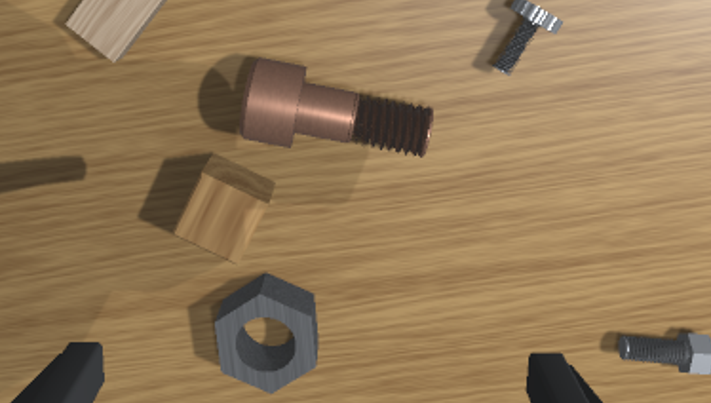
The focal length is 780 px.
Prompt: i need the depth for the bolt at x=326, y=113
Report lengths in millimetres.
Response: 278 mm.

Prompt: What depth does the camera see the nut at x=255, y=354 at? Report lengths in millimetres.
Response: 329 mm.

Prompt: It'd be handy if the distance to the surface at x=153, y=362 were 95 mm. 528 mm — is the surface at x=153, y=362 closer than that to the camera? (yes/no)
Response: Yes.

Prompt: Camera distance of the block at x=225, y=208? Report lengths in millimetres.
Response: 288 mm.

